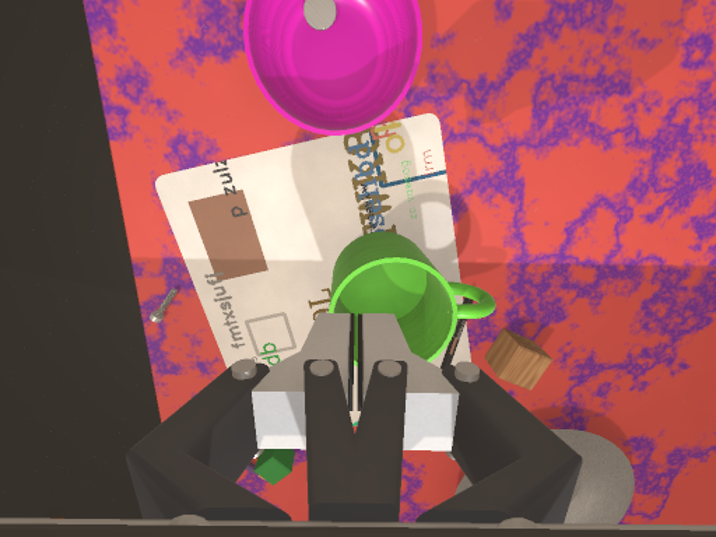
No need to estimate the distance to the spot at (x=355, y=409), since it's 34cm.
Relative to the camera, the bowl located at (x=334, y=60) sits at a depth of 24.2cm.
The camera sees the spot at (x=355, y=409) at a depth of 34cm.
